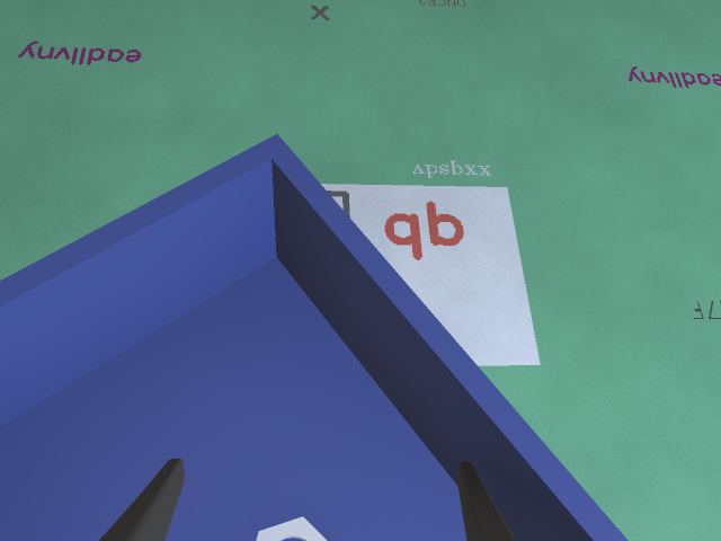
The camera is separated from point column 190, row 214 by 140 millimetres.
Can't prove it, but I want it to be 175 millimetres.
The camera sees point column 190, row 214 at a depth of 140 millimetres.
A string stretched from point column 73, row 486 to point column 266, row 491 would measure 49 millimetres.
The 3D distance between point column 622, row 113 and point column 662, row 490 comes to 142 millimetres.
